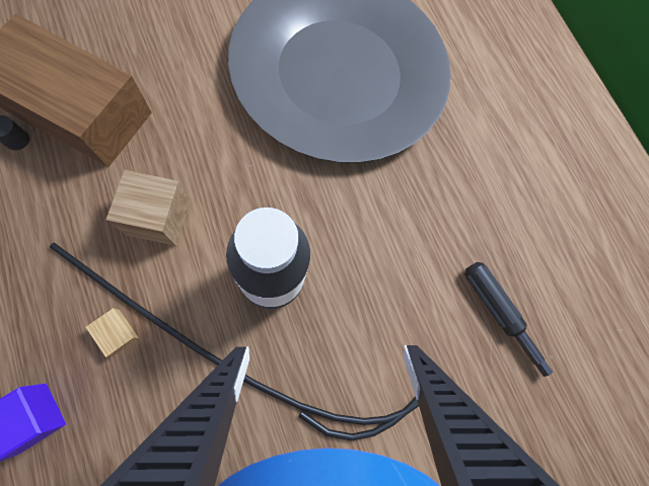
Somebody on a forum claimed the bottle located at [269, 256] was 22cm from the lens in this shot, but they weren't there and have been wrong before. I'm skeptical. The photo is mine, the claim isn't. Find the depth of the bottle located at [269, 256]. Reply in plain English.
Depth: 18.4cm.
